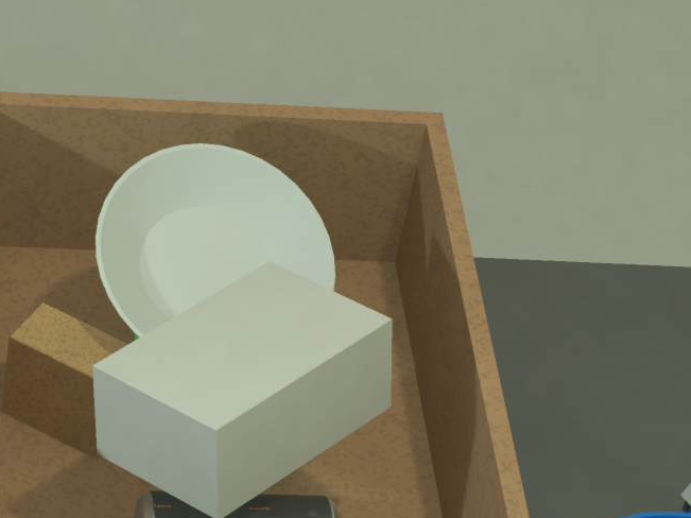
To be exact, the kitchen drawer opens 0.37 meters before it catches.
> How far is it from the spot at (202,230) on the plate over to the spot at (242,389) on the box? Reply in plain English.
Estimated: 0.2 meters.
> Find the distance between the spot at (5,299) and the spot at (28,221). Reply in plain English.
Around 0.06 meters, point to point.
